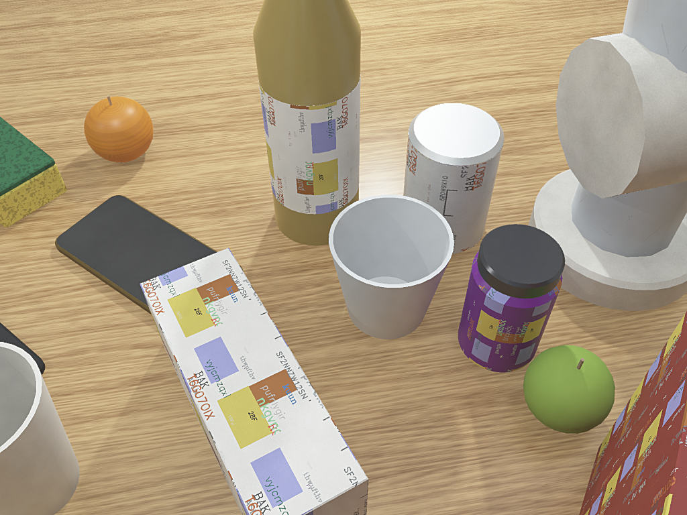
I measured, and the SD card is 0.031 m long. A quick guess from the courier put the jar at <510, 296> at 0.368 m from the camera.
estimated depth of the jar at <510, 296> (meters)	0.443
